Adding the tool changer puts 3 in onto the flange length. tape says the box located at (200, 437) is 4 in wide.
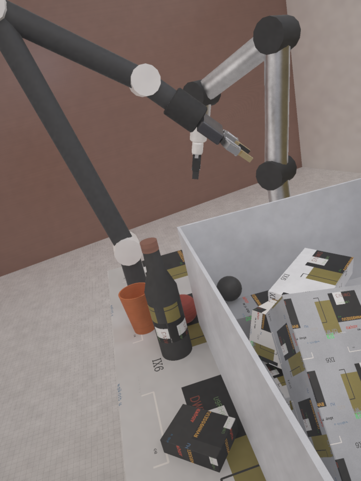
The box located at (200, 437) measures 4 in across.
